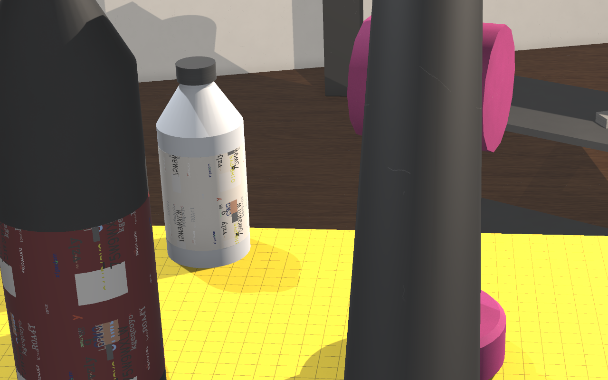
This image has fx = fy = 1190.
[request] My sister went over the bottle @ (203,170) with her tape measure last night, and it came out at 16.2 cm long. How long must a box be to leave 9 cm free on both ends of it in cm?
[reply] 34.2 cm.
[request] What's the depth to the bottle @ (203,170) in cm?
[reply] Approx. 88.6 cm.
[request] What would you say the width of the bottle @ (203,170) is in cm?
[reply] Approx. 6.5 cm.
